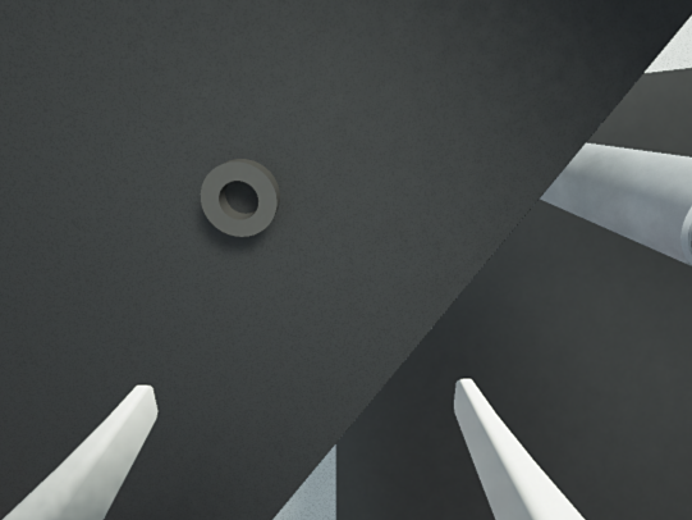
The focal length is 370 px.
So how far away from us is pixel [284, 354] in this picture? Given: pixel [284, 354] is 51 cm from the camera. Pixel [284, 354] has a depth from the camera of 51 cm.
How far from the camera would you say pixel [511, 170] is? The camera is separated from pixel [511, 170] by 42.3 cm.
